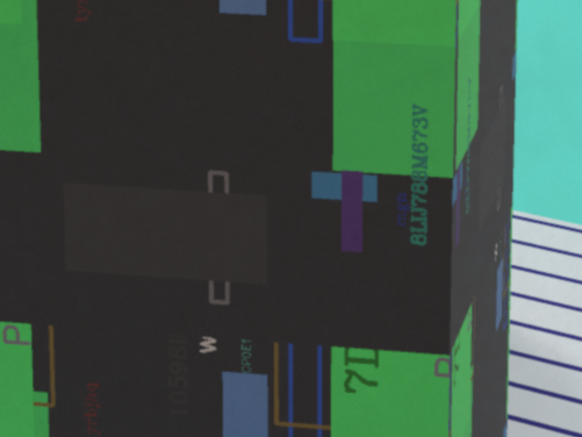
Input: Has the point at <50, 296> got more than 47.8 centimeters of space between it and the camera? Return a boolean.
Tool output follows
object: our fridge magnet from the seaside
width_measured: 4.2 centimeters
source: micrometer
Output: false
